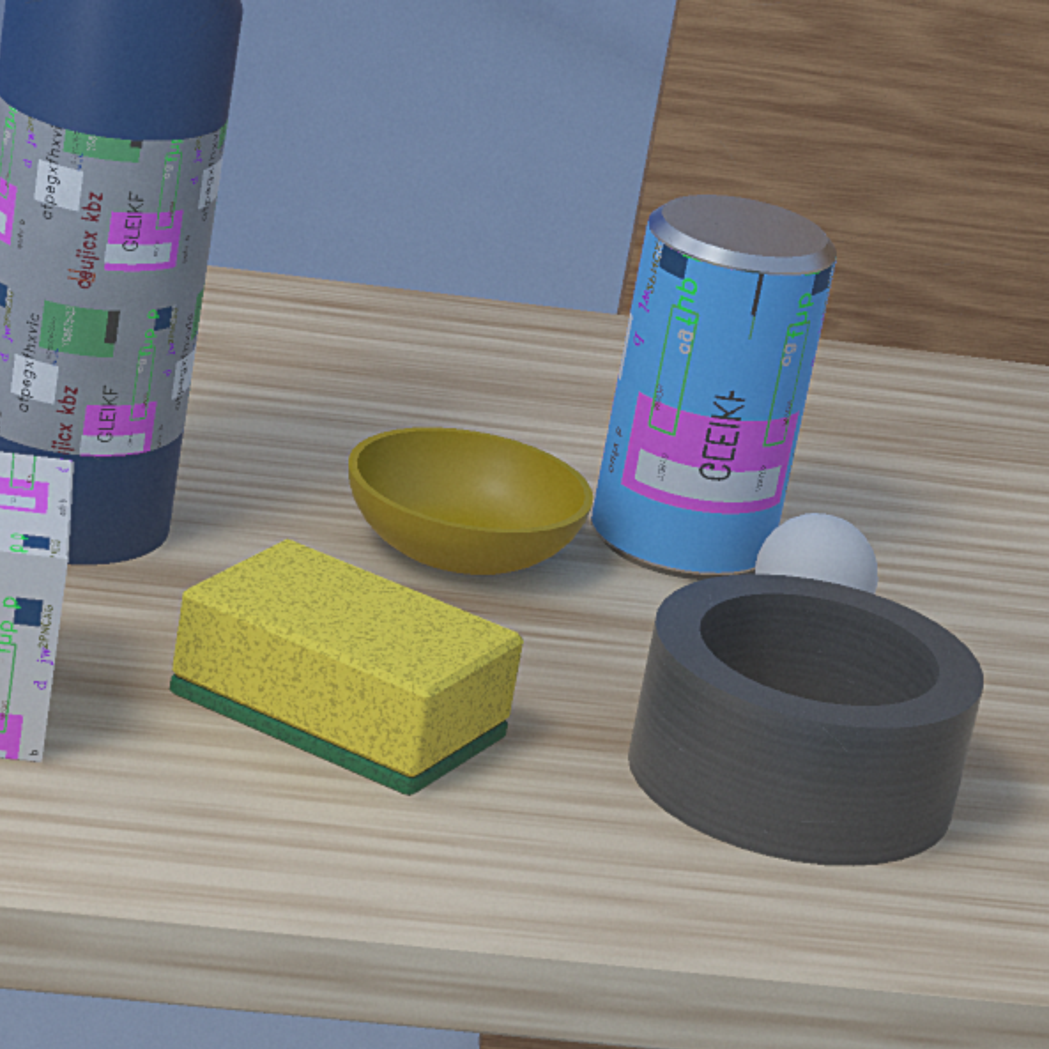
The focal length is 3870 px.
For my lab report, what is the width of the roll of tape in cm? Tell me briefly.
10.2 centimeters wide.

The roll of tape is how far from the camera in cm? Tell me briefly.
Maybe 116.5 centimeters.

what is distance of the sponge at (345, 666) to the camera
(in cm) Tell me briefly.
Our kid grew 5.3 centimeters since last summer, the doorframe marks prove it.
117.5 centimeters.

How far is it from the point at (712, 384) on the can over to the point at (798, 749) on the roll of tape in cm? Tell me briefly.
Somewhere around 19.7 centimeters.

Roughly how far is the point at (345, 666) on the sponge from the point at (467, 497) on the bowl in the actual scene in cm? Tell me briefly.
20.7 centimeters

